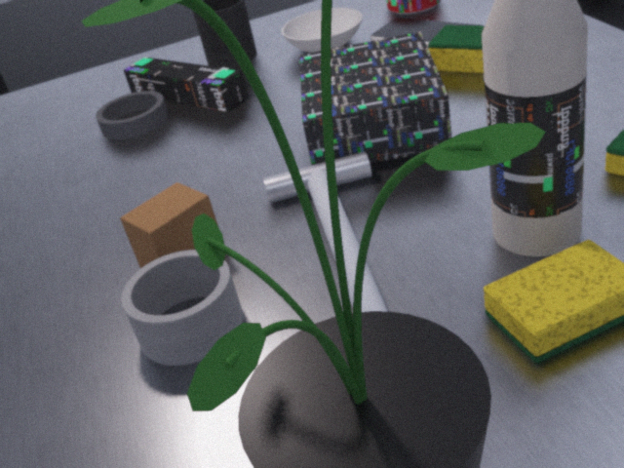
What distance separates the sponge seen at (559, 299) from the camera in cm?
54.1 cm
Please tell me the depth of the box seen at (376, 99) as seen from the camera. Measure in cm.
78.4 cm
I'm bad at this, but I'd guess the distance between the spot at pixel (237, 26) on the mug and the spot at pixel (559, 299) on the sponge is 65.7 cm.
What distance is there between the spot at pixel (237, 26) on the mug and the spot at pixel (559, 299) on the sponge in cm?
70.2 cm
